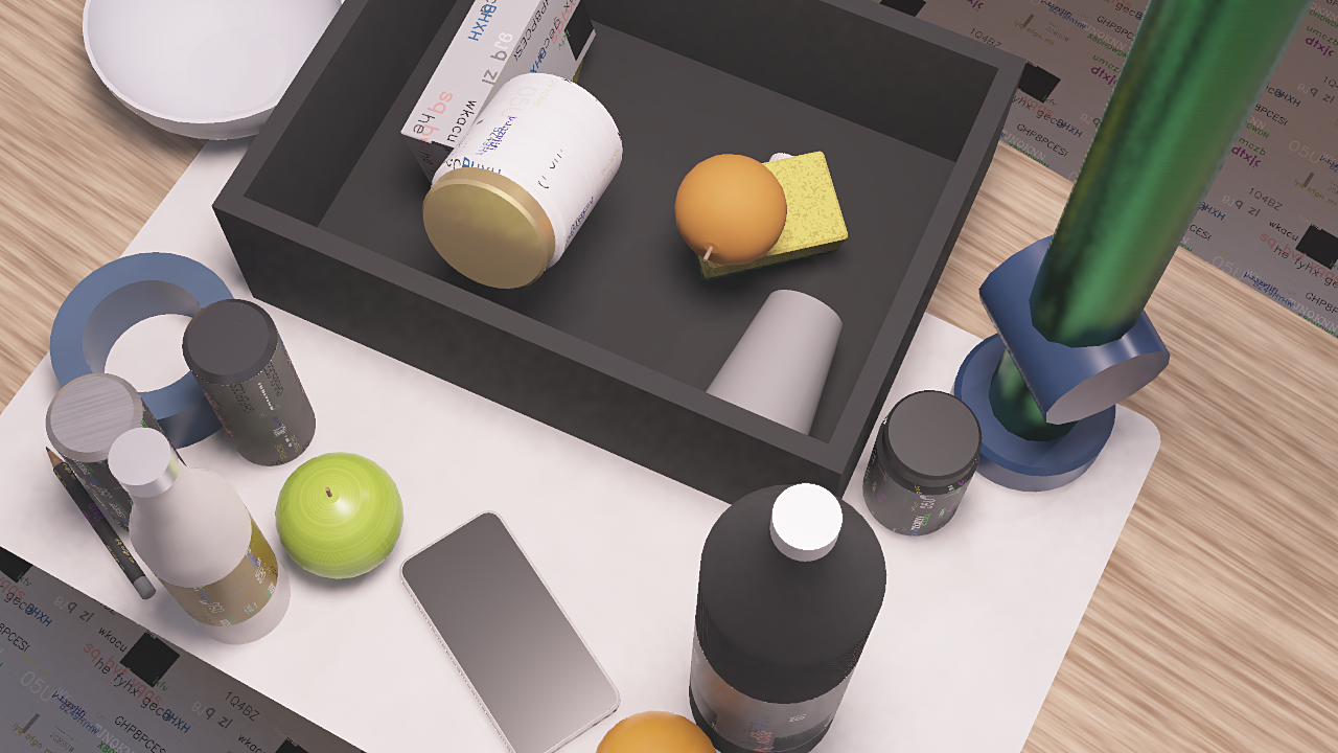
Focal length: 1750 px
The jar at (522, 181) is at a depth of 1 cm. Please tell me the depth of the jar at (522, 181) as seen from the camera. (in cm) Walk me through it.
1 cm can't be right, so I'll go by the picture.
Actual size ≈ 12.9 cm
Edge pixels: (460, 271), (581, 89)
Apparent size = √((581 − 460)² + (271 − 89)²) = 219 px
Depth = focal length × actual size / apparent size = 1750 × 12.9 / 219 = 103.1 cm
